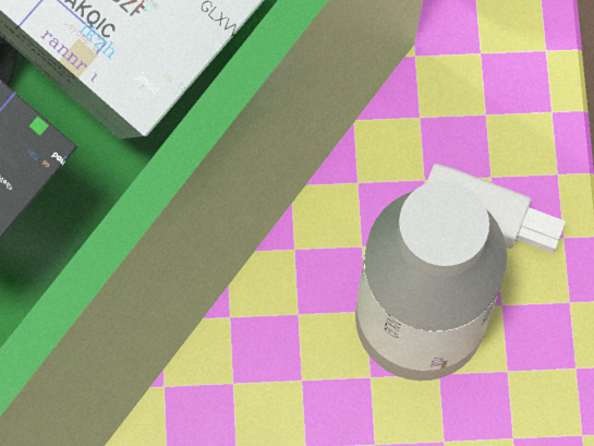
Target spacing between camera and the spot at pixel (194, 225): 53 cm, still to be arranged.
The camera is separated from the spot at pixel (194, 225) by 84.5 cm.
